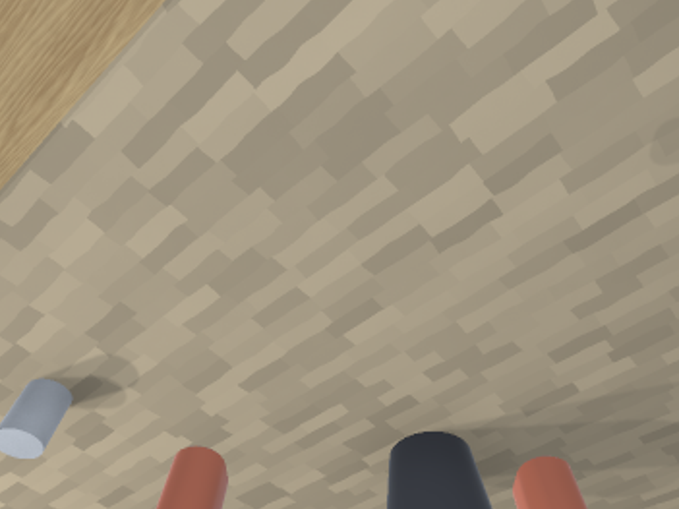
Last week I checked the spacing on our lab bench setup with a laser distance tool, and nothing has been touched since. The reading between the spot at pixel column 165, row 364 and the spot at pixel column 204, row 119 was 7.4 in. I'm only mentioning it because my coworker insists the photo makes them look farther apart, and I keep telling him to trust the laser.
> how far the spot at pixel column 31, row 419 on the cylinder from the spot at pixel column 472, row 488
about 12.1 in
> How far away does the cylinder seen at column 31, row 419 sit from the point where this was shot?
about 13.4 in
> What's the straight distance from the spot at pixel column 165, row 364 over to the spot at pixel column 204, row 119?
7.4 in
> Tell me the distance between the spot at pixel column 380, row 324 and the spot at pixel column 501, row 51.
about 7.1 in
